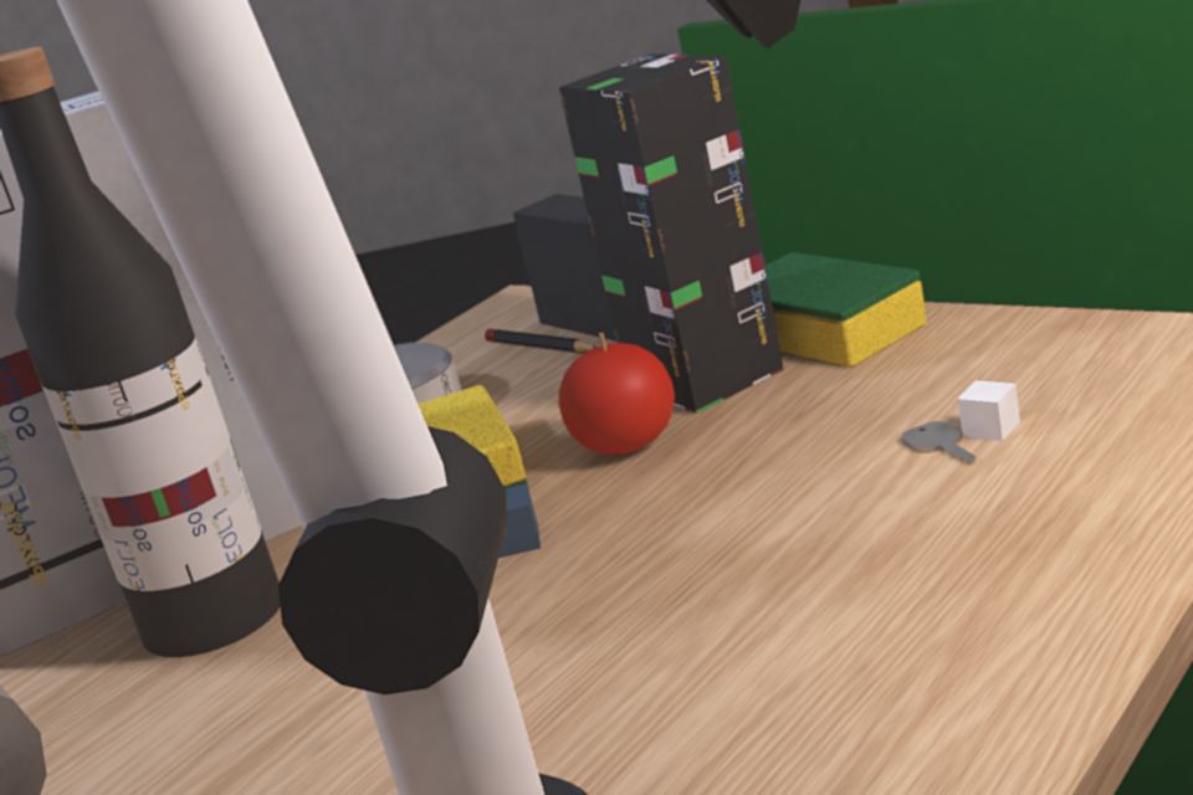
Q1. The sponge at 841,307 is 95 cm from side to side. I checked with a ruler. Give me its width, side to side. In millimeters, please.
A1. 95 cm can't be right. It looks like about 95 millimeters.

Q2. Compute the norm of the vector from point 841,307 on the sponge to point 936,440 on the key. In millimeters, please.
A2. About 139 millimeters, straight-line.

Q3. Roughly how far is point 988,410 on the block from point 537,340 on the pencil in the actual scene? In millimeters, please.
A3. That's roughly 371 millimeters.

